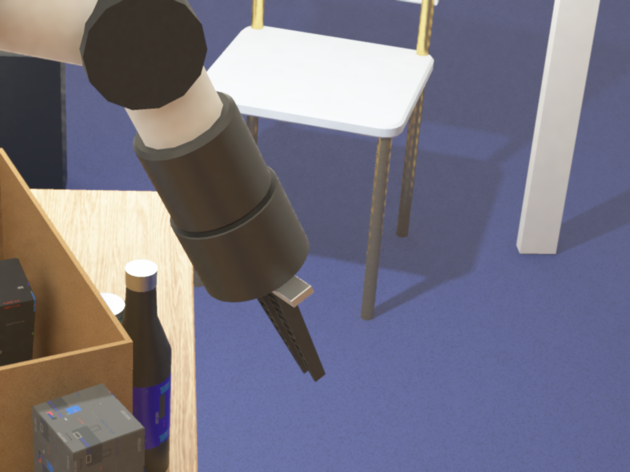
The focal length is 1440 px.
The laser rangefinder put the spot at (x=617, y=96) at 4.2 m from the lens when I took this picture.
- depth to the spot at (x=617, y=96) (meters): 4.2
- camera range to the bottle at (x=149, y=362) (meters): 1.4
